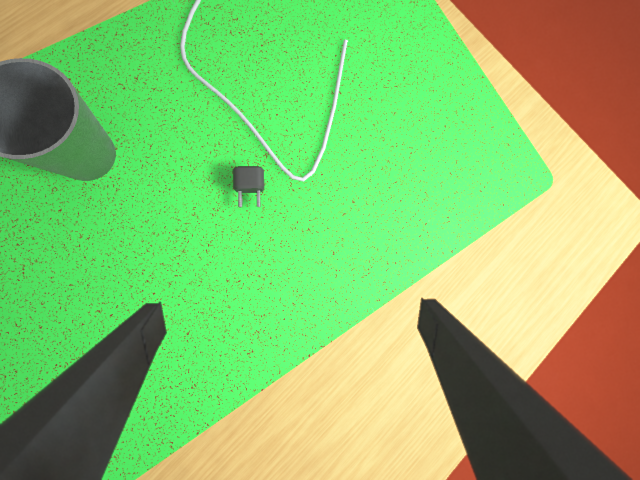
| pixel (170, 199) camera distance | 38 centimetres |
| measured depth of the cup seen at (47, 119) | 34 centimetres |
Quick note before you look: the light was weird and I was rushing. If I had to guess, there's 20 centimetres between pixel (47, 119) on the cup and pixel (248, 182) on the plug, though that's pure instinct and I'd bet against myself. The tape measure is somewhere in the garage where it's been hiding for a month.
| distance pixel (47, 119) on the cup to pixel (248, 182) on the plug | 19 centimetres |
